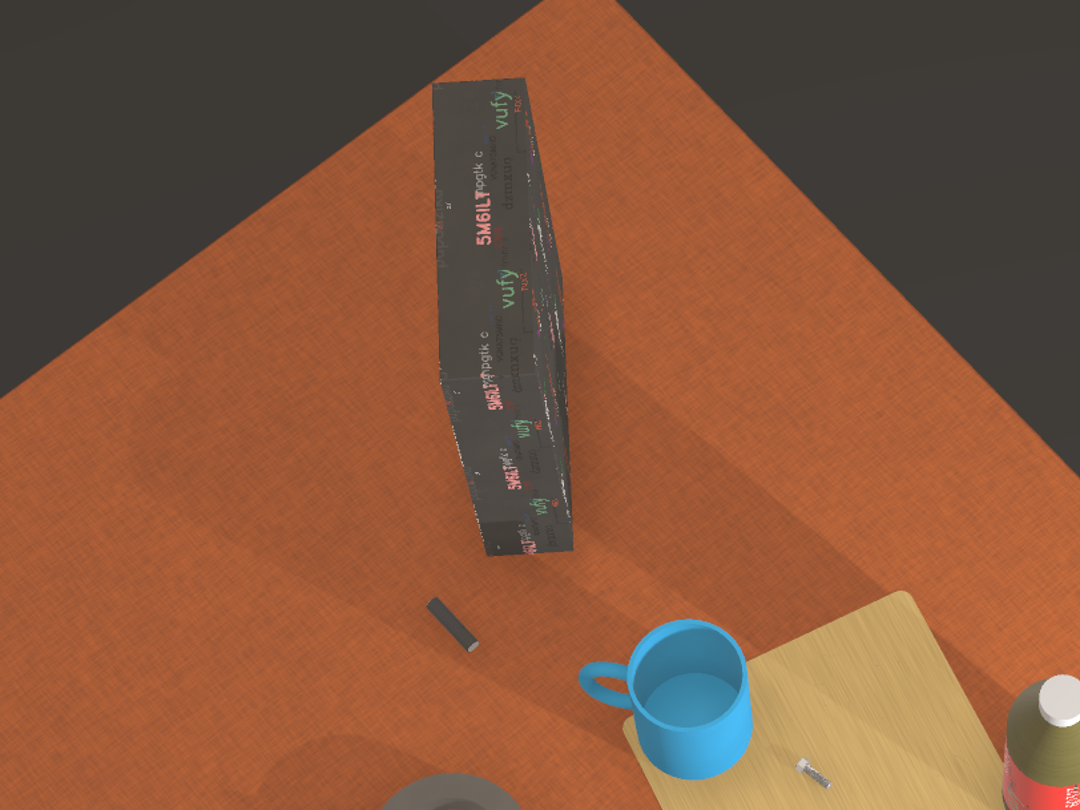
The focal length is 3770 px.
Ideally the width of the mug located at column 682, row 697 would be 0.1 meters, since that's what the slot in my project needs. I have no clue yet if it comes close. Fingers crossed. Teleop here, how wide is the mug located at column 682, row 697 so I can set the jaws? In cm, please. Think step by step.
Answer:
Depth ≈ 248.3 cm
Opposite edges: (638, 642), (742, 755)
Span in pixels = √((742 − 638)² + (755 − 642)²) = 154 px
Physical span = depth × span in pixels ÷ focal length = 248.3 × 154 ÷ 3770 = 10.1 cm
